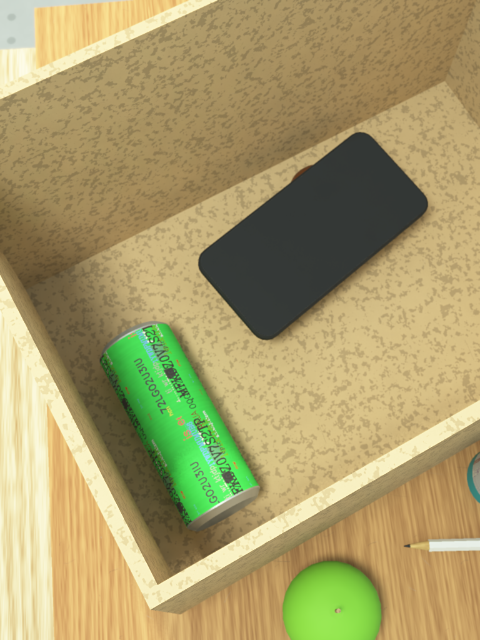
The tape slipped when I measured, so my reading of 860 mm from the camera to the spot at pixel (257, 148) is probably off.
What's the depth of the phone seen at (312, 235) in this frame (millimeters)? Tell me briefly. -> The distance between the lens and the phone seen at (312, 235) is 604 mm.
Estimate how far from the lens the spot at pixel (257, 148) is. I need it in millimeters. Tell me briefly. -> The depth of the spot at pixel (257, 148) is 634 mm.
